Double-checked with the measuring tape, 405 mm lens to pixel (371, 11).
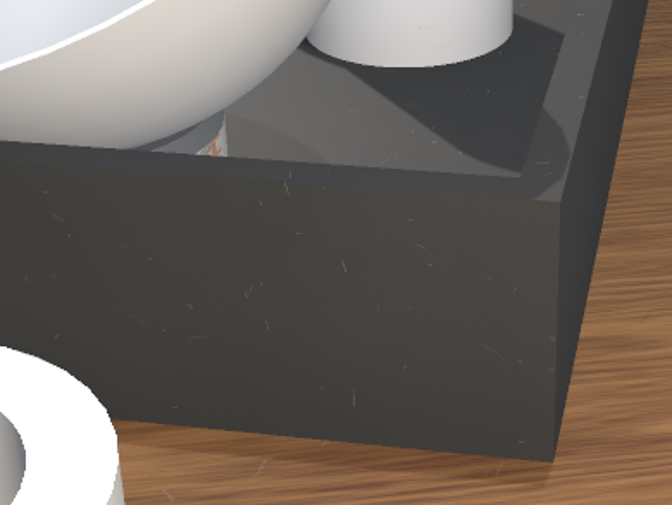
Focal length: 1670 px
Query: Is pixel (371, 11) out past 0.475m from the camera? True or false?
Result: False.
